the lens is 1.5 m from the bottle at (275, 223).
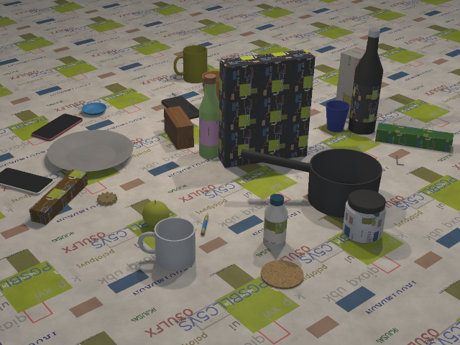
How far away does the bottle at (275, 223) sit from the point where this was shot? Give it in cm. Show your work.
Depth ≈ 150.0 cm (as stated)
No estimate is needed, so the answer is 150.0 cm.
